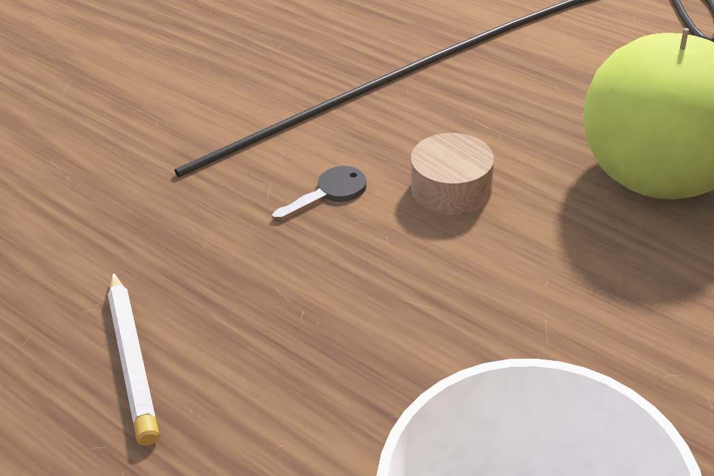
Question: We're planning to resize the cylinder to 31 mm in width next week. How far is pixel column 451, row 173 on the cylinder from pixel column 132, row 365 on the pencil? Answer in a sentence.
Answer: The 3D distance between pixel column 451, row 173 on the cylinder and pixel column 132, row 365 on the pencil comes to 171 mm.

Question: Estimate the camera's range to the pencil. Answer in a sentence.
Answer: The depth at the pencil is 392 mm.

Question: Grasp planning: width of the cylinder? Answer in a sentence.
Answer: The cylinder measures 39 mm across.

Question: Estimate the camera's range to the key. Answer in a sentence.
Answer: Relative to the camera, the key sits at a depth of 486 mm.

